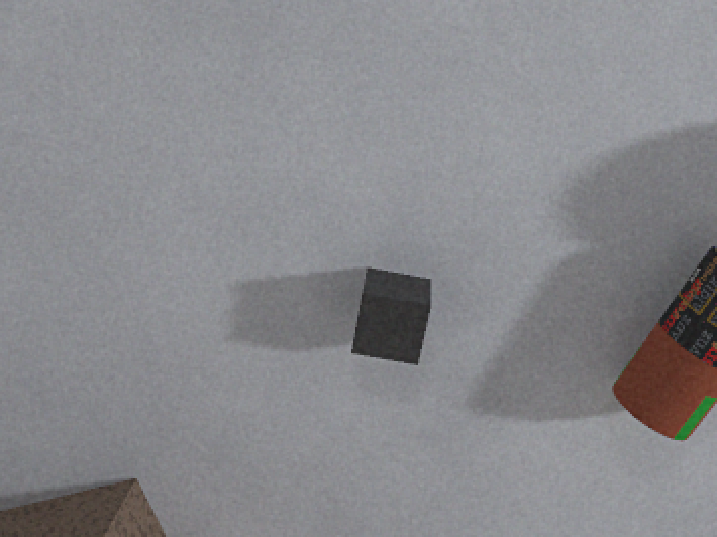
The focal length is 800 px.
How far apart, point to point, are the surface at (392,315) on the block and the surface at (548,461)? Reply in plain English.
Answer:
I get 8 centimetres.
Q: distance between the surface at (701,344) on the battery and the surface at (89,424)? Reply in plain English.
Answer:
Looks like 18.8 centimetres.
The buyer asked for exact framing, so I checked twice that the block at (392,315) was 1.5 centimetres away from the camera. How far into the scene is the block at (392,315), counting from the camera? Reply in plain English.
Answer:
That 1.5 centimetres doesn't fit this picture. I'd estimate 21.9 centimetres.
